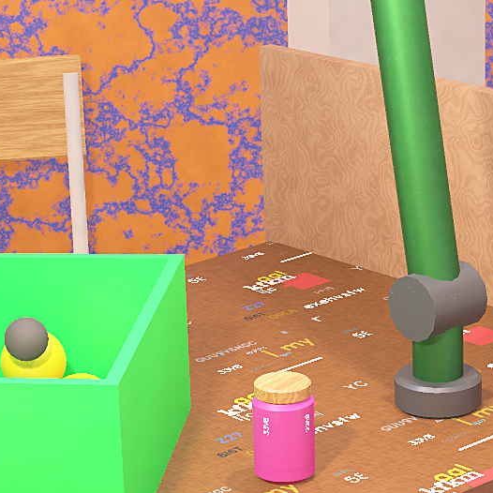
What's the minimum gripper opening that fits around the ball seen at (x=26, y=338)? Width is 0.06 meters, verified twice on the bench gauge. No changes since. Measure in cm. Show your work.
Actual span = 6.0 cm, as given
Answer: 6.0 cm
